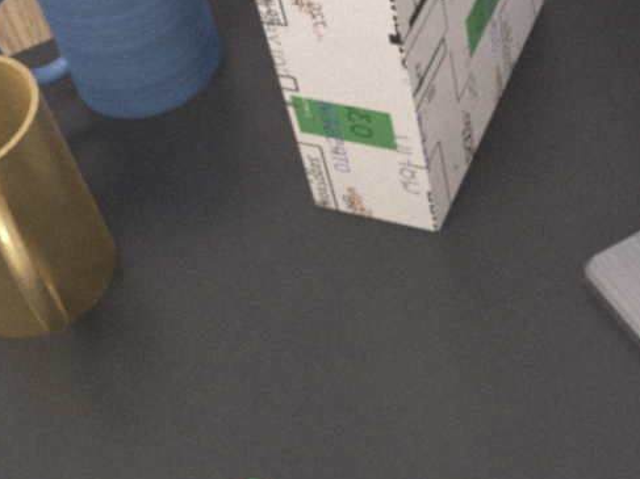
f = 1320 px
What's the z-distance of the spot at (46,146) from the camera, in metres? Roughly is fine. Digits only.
0.55
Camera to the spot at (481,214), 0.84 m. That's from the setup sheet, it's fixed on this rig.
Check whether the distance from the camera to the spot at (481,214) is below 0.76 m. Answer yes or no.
No.
